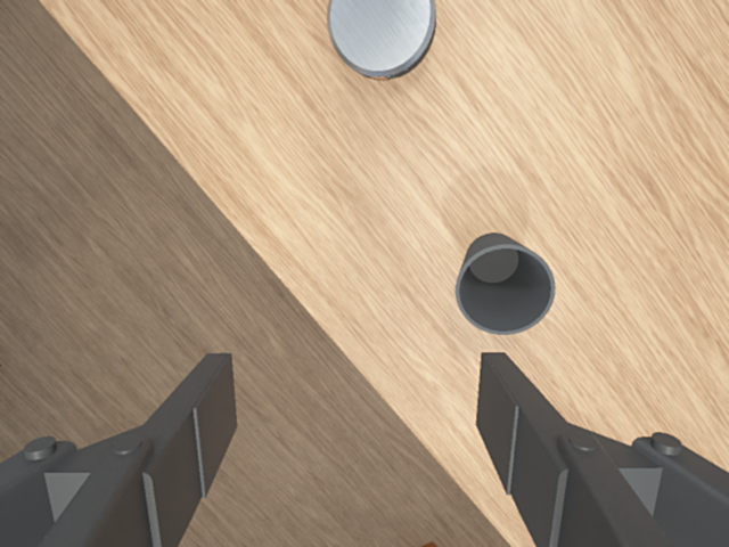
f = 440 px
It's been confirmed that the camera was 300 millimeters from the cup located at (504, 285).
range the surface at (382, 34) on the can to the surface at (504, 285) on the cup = 174 millimeters
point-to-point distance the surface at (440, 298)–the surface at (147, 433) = 272 millimeters
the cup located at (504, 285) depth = 300 millimeters
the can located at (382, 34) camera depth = 252 millimeters
